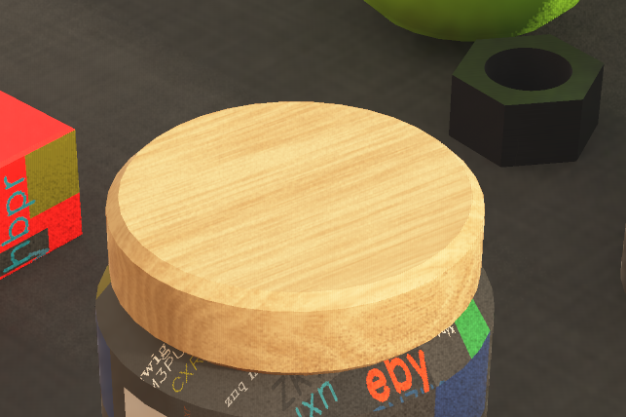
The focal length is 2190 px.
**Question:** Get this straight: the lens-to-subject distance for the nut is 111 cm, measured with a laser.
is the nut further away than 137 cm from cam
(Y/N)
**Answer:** N.

